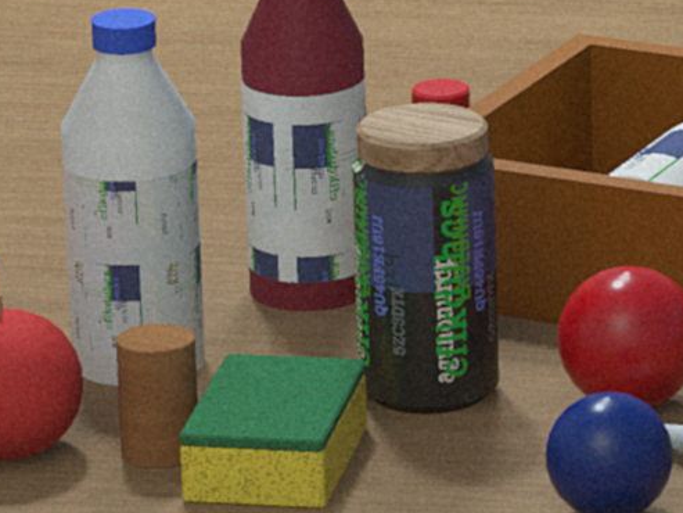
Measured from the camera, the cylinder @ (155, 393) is 2.8 metres away.
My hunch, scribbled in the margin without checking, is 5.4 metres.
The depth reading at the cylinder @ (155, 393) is 2.8 metres.
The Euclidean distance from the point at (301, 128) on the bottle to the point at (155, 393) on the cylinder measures 0.21 metres.
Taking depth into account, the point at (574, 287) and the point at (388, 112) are 0.16 metres apart.
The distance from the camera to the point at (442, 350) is 2.85 metres.
